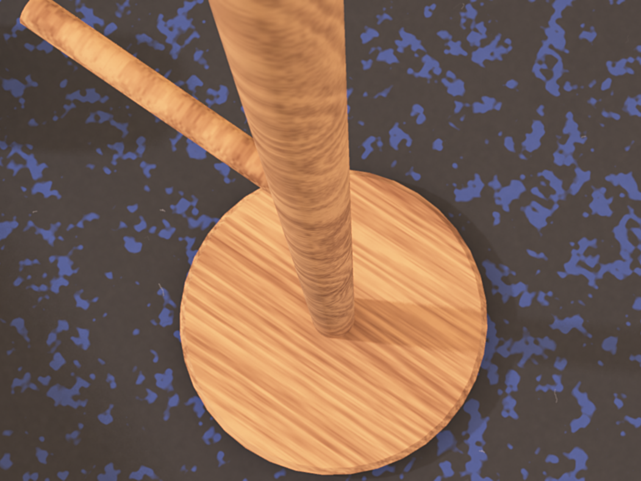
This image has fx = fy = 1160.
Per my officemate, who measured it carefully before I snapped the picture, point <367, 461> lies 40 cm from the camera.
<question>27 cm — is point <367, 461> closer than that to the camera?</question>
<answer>no</answer>
